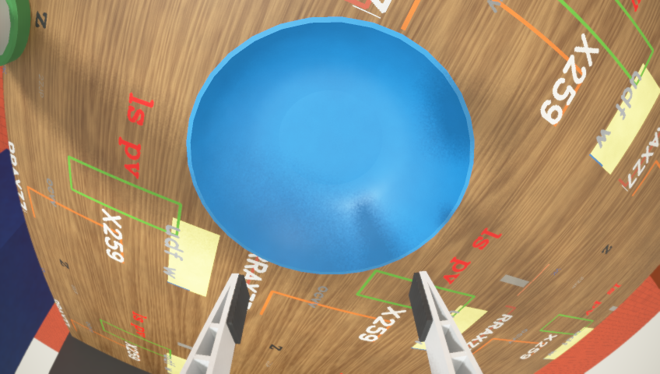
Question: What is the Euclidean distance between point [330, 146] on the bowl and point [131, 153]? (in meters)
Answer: 0.184

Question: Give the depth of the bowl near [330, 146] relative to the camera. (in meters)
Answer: 0.243

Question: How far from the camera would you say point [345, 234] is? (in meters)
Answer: 0.263

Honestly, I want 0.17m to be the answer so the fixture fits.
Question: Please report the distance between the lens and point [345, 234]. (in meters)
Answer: 0.263

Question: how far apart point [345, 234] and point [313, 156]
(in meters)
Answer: 0.07

